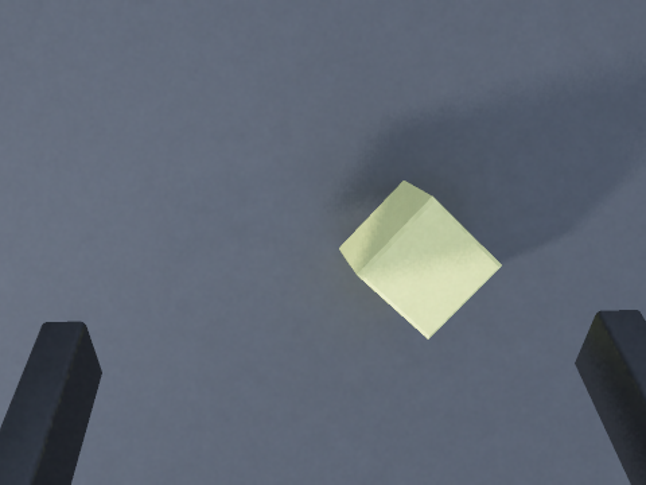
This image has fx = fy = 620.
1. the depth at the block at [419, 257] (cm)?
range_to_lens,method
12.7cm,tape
12.7 centimetres.
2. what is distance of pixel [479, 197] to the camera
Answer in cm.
14.9 centimetres.
